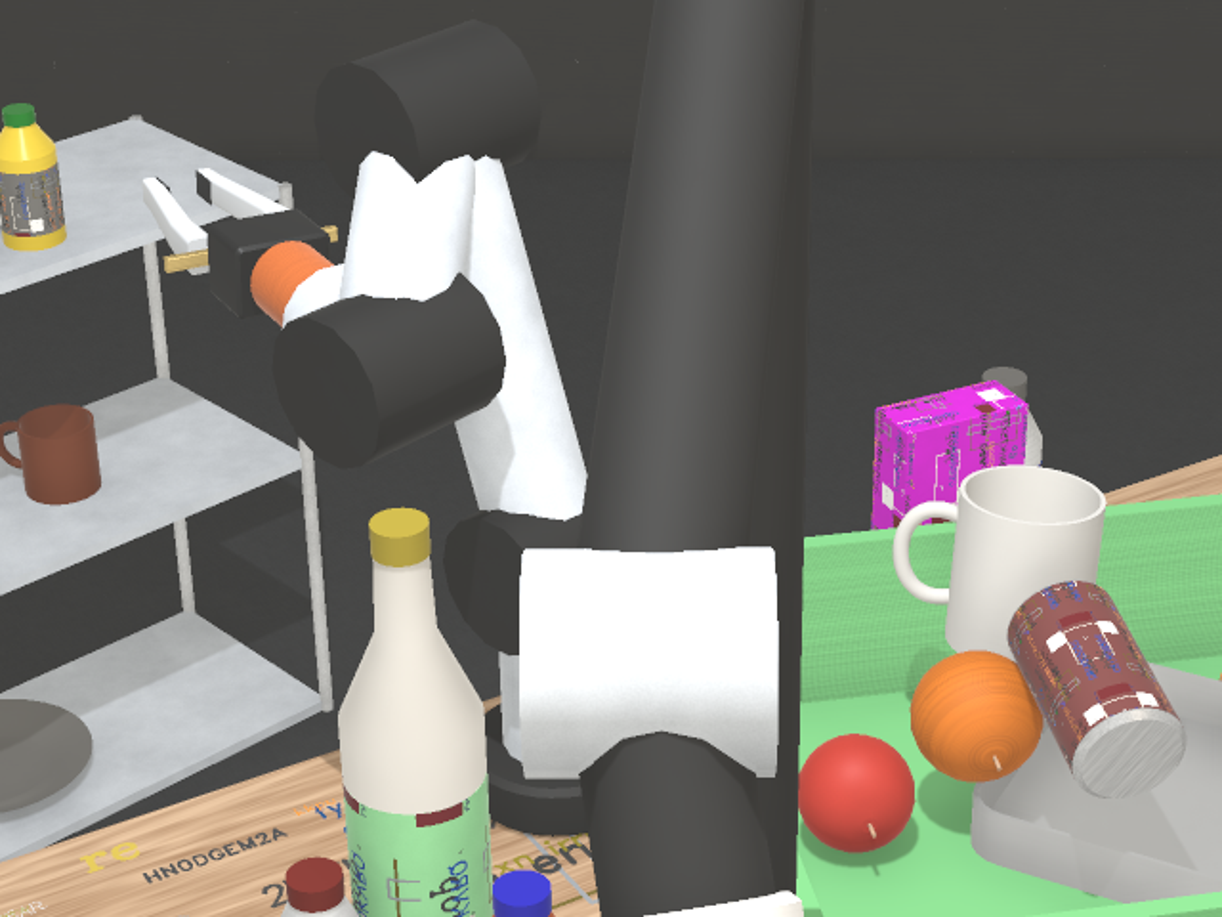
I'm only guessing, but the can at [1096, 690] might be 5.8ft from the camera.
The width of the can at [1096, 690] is 0.2ft.
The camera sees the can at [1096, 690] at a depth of 4.7ft.
